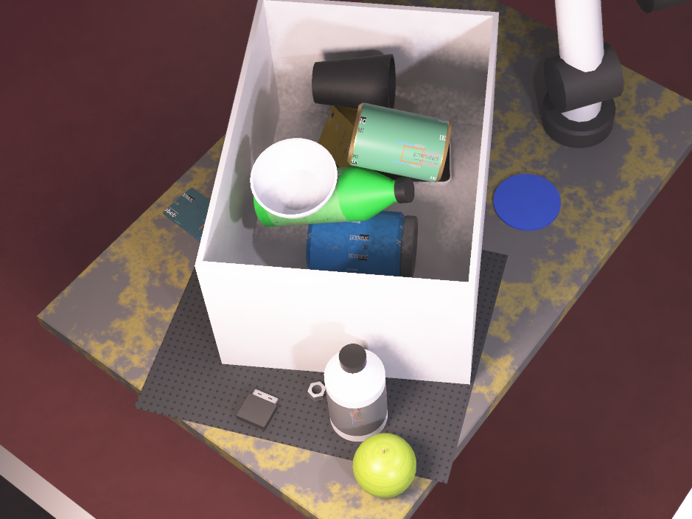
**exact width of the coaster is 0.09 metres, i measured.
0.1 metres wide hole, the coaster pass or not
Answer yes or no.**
yes

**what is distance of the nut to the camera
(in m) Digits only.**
1.61

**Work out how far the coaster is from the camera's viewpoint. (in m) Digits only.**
1.78

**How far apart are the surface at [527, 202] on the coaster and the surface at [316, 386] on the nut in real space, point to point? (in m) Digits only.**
0.39

